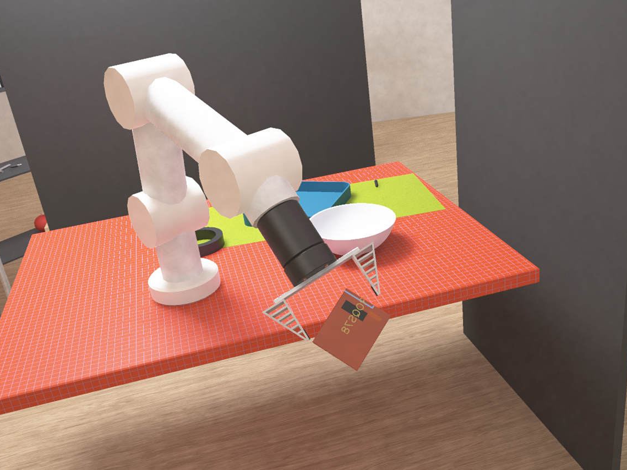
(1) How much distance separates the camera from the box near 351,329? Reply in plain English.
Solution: I'd estimate 866mm.
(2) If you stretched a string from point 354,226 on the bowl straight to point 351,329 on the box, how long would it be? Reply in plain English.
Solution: ~537mm
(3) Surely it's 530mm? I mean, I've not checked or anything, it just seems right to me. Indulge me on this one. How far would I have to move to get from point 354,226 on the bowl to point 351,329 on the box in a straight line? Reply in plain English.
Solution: Straight line: 537mm.
